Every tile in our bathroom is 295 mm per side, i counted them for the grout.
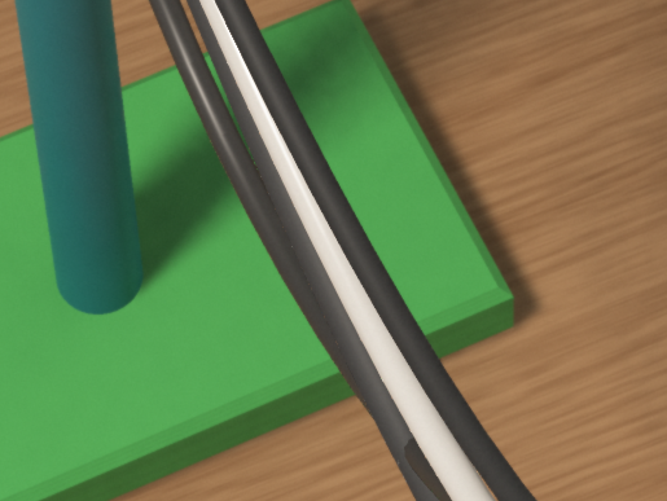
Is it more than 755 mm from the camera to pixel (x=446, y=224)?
yes
